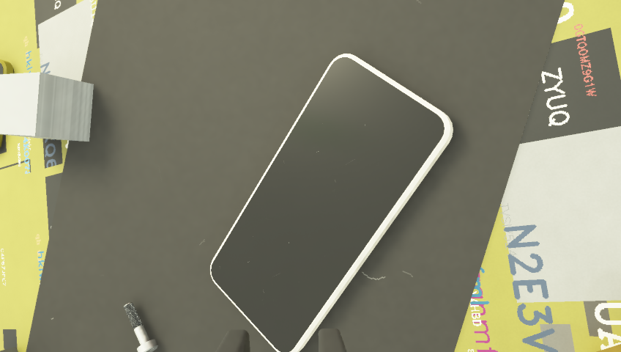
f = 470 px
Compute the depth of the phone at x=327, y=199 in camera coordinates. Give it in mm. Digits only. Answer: 225
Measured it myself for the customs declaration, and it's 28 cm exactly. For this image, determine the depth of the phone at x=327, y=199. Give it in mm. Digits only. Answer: 280
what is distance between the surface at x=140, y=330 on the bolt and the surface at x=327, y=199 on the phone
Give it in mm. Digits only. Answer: 189
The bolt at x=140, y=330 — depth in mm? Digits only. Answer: 357
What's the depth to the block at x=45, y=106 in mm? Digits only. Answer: 373
